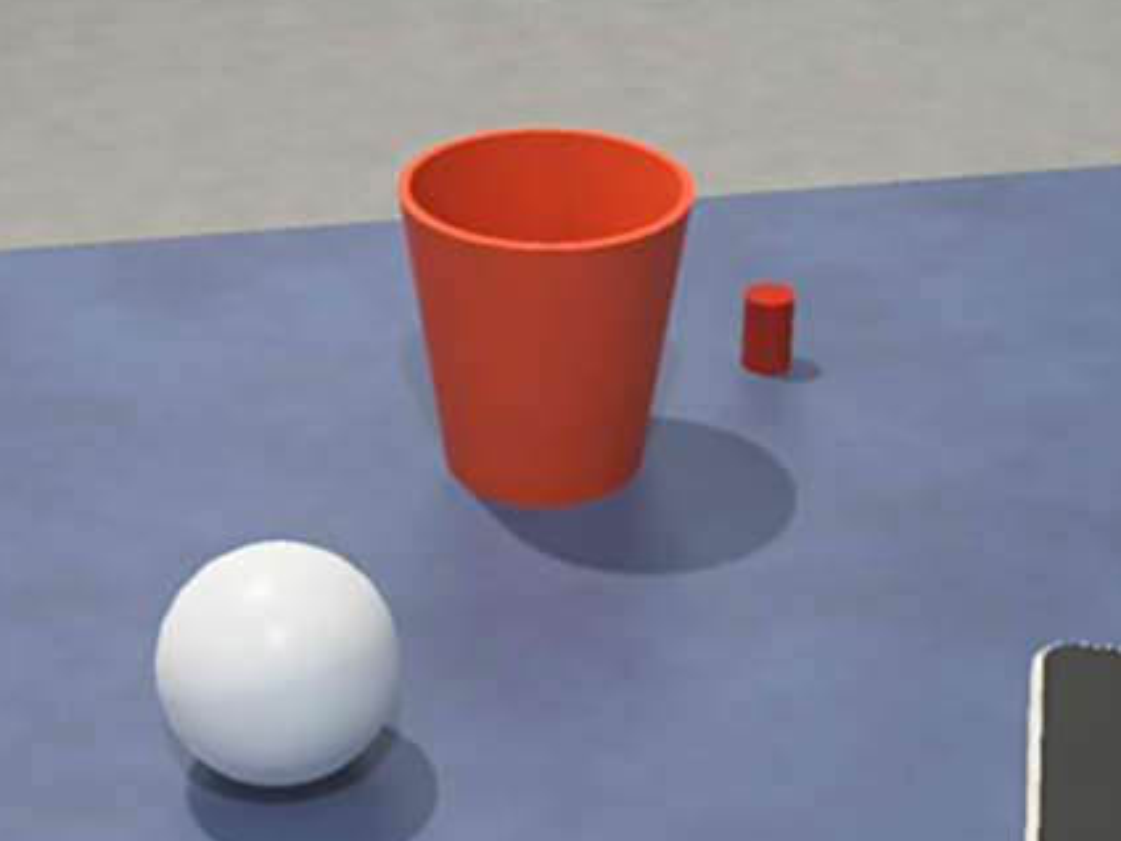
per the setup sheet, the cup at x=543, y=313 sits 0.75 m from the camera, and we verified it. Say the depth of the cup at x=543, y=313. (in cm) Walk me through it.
Distance from the camera: about 75.0 cm (from the question)
There's nothing to calculate: the depth is 75.0 cm.
